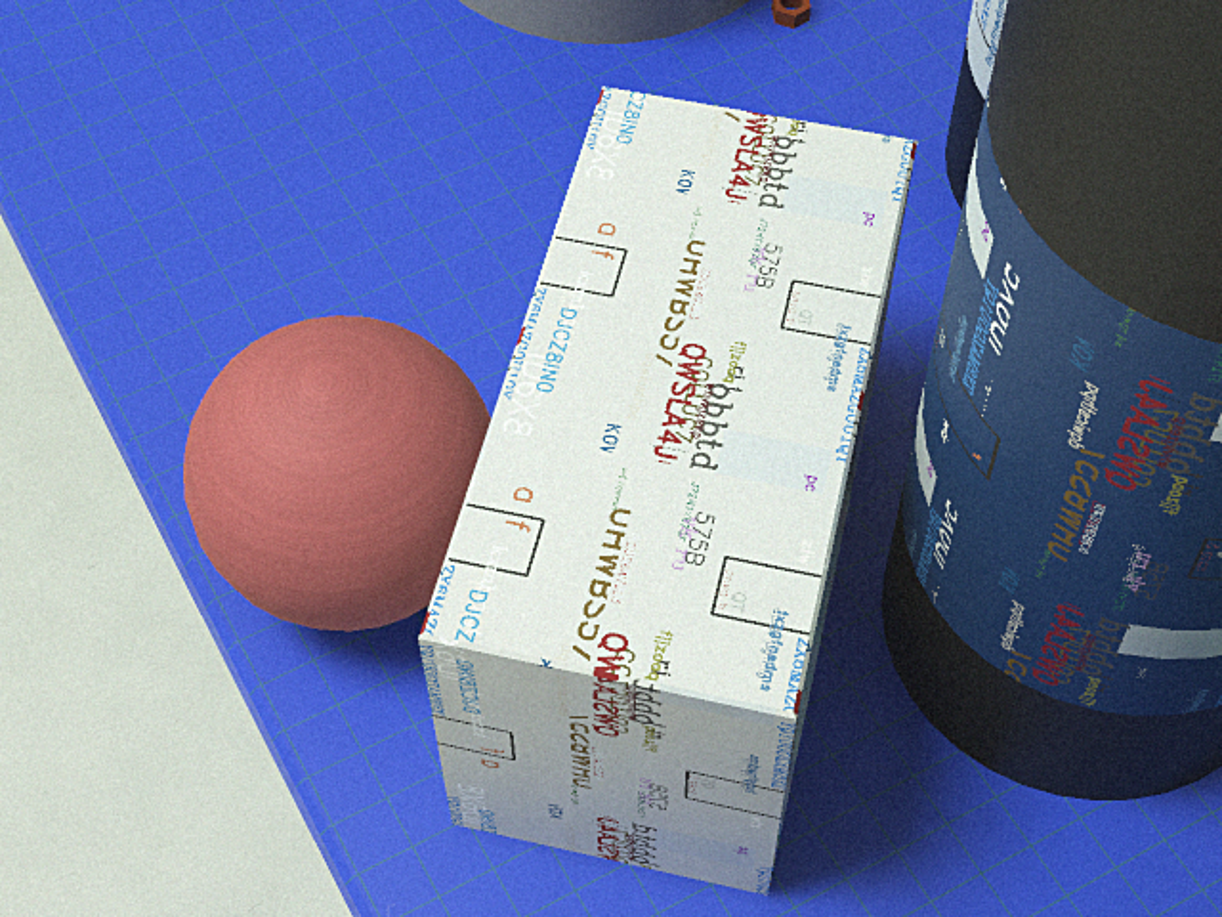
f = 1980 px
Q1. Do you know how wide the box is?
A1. 67 mm

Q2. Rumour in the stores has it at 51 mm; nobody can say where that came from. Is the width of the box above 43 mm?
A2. Yes

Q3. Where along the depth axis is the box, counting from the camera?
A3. 360 mm

